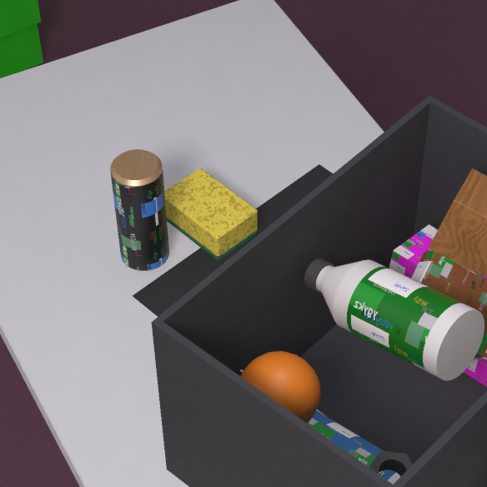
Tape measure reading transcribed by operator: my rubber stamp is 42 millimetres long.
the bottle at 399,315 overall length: 179 millimetres
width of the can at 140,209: 52 millimetres
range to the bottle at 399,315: 1192 millimetres
